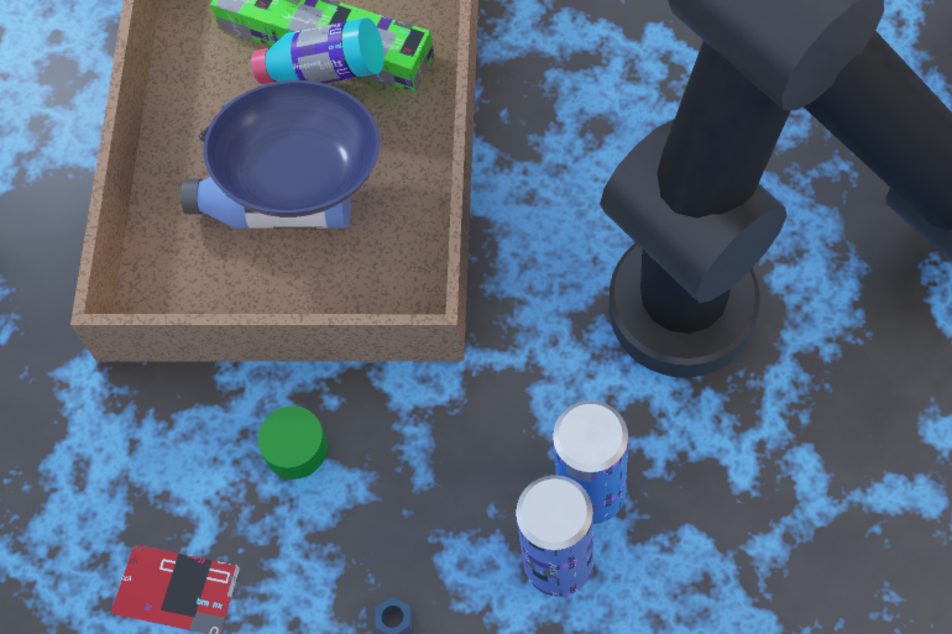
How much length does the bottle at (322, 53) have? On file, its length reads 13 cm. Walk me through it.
True size = 13.0 cm (given)
No estimate is needed, so the answer is 13.0 cm.
